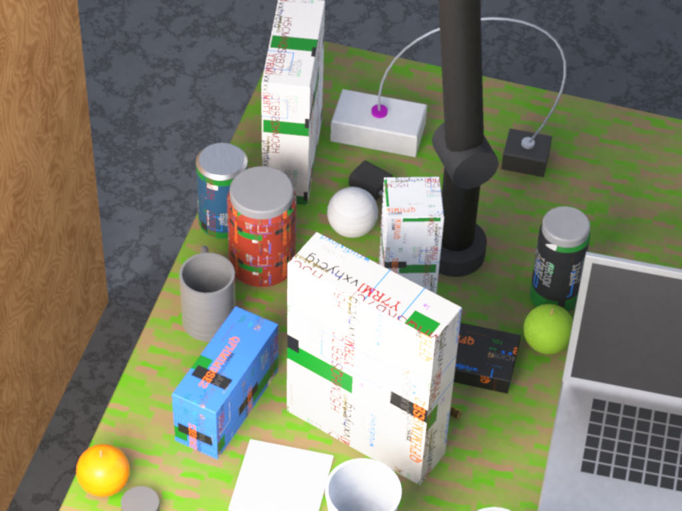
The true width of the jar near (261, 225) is 0.08 meters.
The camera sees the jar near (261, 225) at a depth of 2.4 meters.
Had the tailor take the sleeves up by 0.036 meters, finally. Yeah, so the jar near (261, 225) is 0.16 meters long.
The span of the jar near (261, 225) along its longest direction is 0.16 meters.
